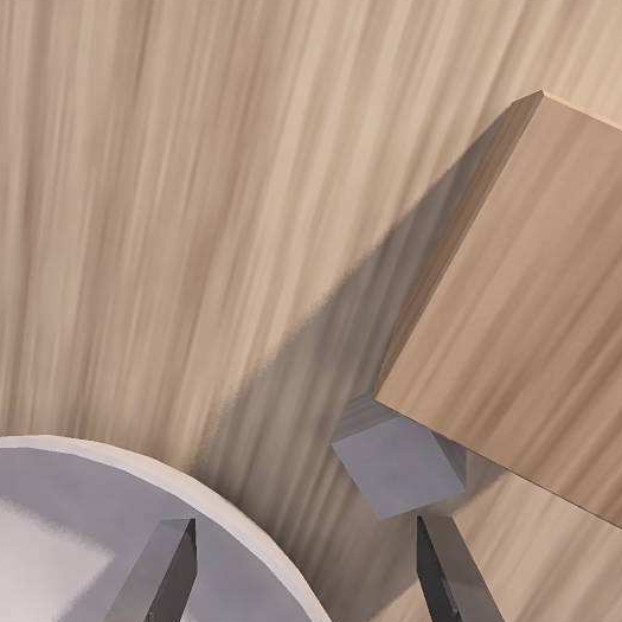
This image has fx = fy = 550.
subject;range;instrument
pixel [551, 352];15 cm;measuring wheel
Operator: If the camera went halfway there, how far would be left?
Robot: 7.5 cm
